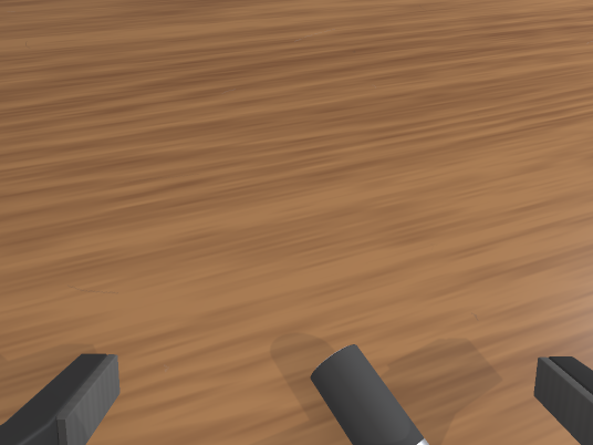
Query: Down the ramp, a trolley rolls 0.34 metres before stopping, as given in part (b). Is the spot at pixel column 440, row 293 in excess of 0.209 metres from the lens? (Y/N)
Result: N
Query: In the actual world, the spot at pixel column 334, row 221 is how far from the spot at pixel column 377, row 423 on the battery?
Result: 0.068 metres
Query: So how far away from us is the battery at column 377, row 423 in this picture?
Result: 0.097 metres
